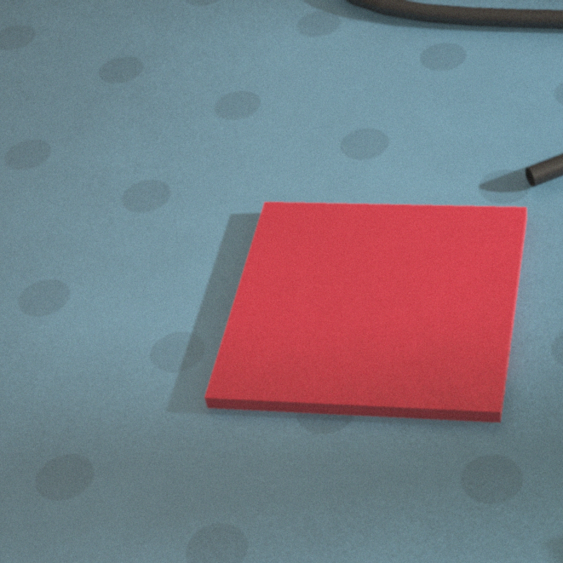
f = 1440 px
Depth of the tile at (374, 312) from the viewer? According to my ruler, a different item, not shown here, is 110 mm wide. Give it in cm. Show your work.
Real size ≈ 8.2 cm
Endpoints: (234, 301), (514, 315)
Apparent size = √((514 - 234)² + (315 - 301)²) = 280 px
Depth = focal length · real size / apparent size = 1440 · 8.2 / 280 = 42.2 cm
